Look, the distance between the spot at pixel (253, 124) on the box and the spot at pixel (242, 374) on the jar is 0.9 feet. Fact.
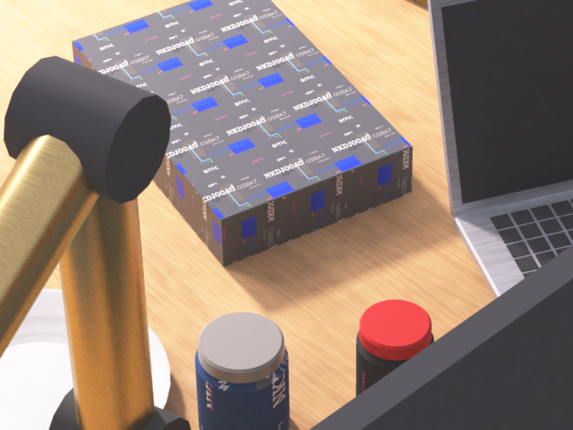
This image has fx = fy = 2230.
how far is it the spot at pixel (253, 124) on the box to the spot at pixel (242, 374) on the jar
0.9 feet
